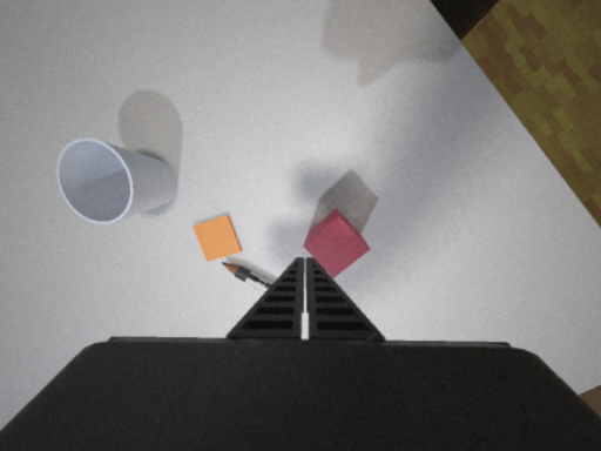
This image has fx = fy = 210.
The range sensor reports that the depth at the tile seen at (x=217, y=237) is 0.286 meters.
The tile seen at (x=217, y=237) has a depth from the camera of 0.286 meters.
